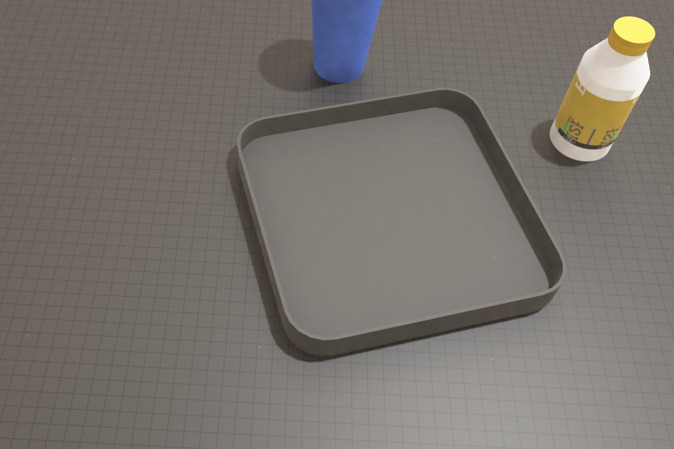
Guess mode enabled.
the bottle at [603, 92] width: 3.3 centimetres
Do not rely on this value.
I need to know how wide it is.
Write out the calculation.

Distance from the camera: about 61.5 cm
Edges: (576, 72), (634, 104)
Apparent span = sqrt((634 - 576)^2 + (104 - 72)^2) = 66 px
Focal length: about 770 px
True span = distance from the camera * apparent span / focal length = 61.5 * 66 / 770 = 5.3 cm
